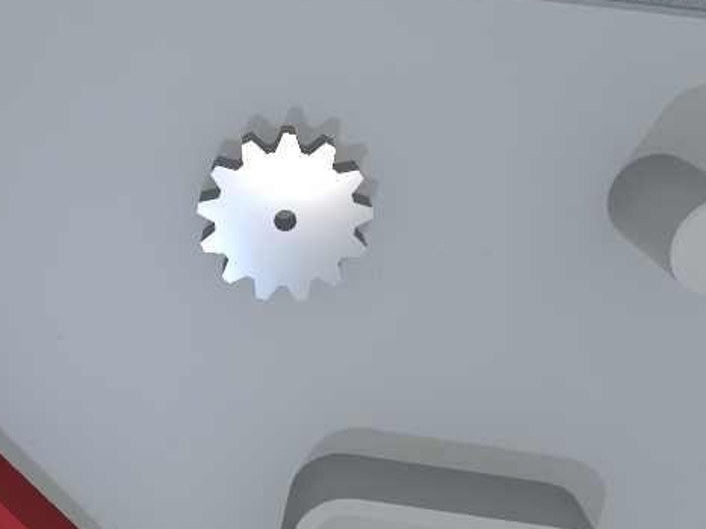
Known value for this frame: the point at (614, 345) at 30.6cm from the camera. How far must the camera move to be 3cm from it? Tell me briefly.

It works out to 27.6cm.

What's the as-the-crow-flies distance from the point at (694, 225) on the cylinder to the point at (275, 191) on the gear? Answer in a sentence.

Taking depth into account, the point at (694, 225) on the cylinder and the point at (275, 191) on the gear are 11.4cm apart.

